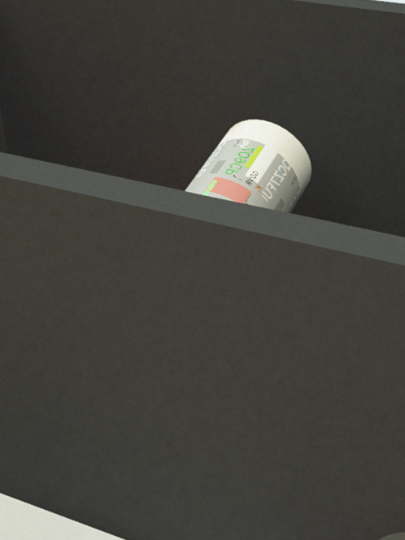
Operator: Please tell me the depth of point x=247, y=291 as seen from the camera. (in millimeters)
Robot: The distance from the camera to point x=247, y=291 is 244 millimetres.
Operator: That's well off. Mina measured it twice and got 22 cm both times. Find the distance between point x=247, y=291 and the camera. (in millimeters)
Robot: The range from the camera to point x=247, y=291 is 220 millimetres.
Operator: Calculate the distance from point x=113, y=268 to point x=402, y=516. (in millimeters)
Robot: As the crow flies, point x=113, y=268 to point x=402, y=516 is 113 millimetres.
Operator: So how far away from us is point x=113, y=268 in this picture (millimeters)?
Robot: The scene depth at point x=113, y=268 is 235 millimetres.
